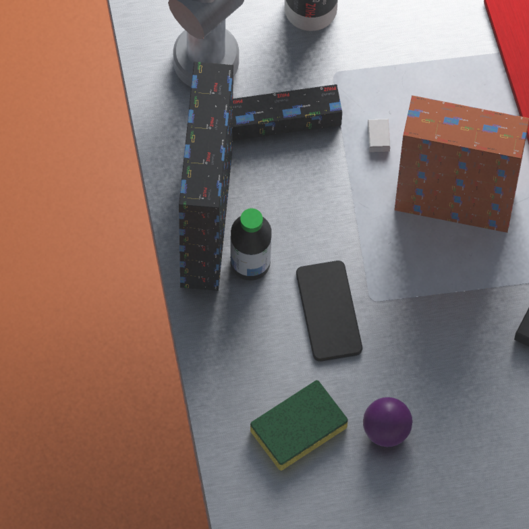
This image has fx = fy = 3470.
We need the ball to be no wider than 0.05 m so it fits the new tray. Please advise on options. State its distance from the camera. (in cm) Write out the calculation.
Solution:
True size ~ 6.5 cm
Edge pixels: (363, 421), (411, 421)
Size in the image = 411 - 363 = 48 px
Depth = focal length * true size / size in the image = 3470 * 6.5 / 48 = 469.9 cm
